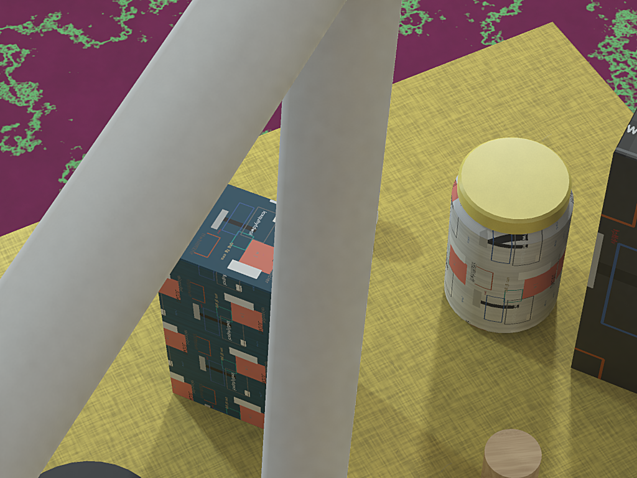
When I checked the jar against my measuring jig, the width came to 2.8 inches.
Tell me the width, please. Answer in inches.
2.8 inches

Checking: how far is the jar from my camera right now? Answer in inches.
approximately 37.5 inches

